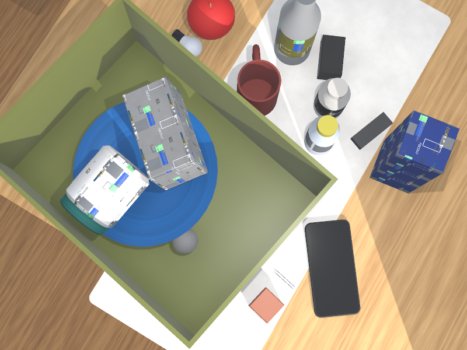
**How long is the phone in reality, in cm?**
14.6

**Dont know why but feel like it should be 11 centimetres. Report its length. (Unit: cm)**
14.6

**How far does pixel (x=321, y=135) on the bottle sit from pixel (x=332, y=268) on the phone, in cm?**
21.3

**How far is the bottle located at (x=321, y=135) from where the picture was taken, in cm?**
108

